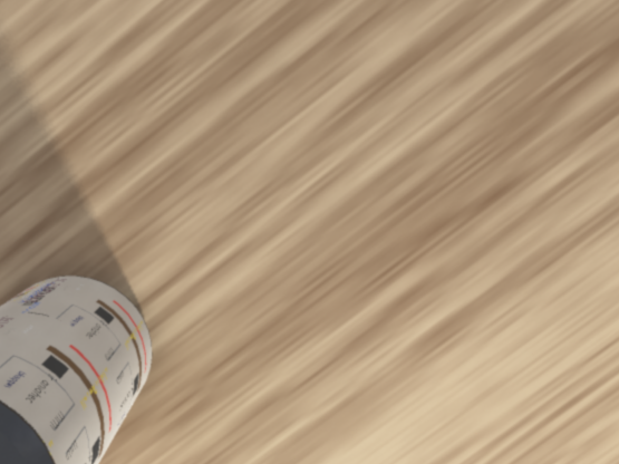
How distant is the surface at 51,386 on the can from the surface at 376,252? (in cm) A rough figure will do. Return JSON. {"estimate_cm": 14}
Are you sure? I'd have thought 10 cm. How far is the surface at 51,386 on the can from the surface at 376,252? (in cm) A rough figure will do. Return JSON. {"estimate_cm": 14}
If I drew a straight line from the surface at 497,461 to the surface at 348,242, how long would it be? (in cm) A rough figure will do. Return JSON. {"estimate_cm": 12}
